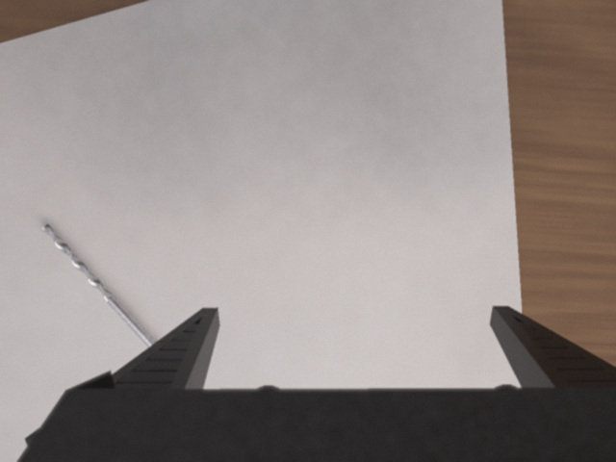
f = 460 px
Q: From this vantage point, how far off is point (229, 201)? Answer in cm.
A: 14.1 cm.
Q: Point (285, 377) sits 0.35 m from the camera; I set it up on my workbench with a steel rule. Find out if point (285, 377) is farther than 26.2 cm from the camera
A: Yes.
